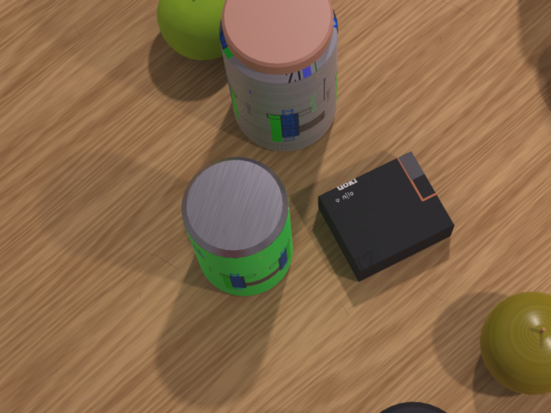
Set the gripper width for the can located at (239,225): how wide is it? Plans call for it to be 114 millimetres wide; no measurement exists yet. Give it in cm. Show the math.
Depth ≈ 73.0 cm
Opposite edges: (188, 233), (289, 220)
Size in the image = √((289 - 188)² + (233 - 220)²) = 102 px
Focal length ≈ 1070 px
Real size = depth · size in the image / focal length = 73.0 · 102 / 1070 = 7.0 cm
